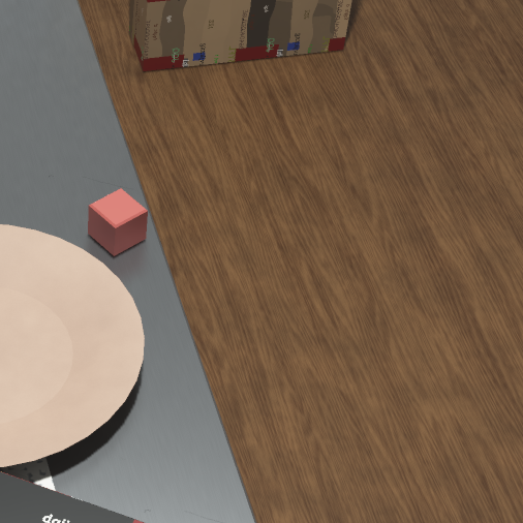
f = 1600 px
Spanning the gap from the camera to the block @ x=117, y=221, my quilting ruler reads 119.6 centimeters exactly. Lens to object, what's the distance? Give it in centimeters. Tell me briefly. From what you told me, 119.6 centimeters.
